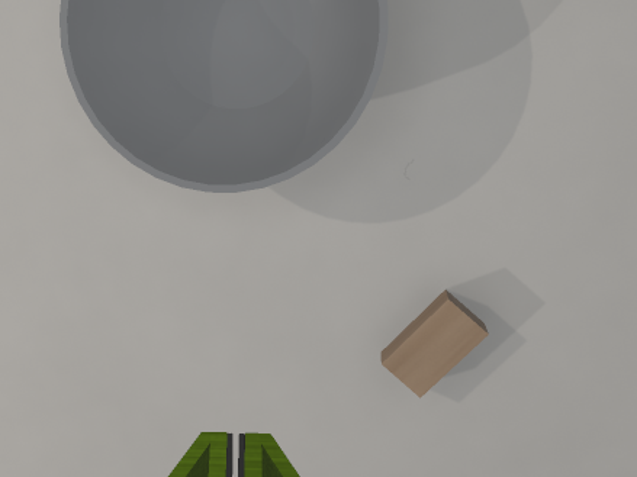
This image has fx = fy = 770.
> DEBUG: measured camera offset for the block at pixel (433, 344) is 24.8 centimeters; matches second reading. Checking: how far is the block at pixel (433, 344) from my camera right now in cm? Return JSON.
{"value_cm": 24.8}
